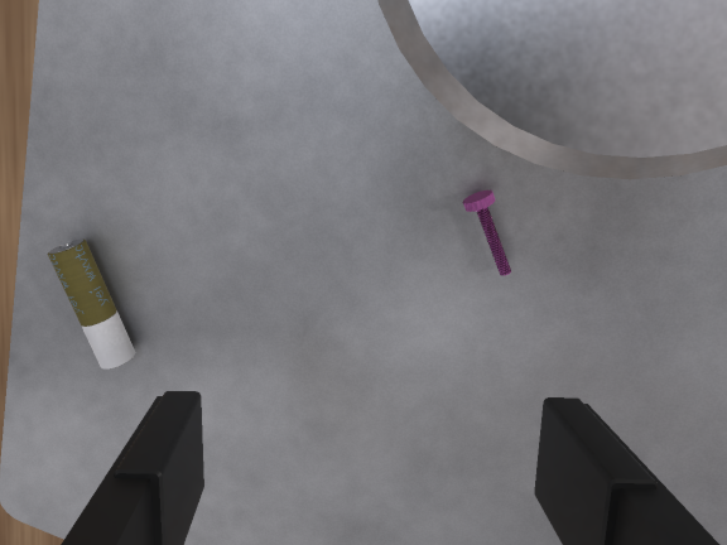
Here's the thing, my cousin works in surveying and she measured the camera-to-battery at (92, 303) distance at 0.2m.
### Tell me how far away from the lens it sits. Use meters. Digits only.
0.2

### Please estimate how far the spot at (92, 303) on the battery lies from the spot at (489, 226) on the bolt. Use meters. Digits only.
0.13

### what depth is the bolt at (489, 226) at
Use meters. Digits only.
0.177

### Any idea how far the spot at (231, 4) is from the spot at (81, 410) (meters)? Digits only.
0.164

